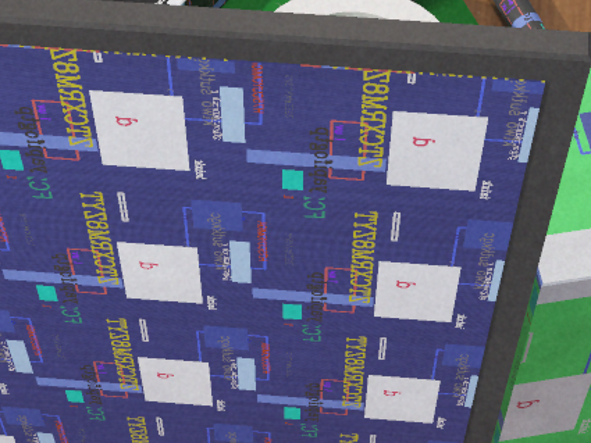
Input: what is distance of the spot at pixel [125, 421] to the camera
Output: Somewhere near 54.2 cm.
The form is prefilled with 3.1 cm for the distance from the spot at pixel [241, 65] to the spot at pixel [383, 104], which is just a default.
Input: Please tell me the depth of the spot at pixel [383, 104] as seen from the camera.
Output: The spot at pixel [383, 104] sits about 37.3 cm away.
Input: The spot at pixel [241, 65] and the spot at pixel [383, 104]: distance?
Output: approx 3.4 cm
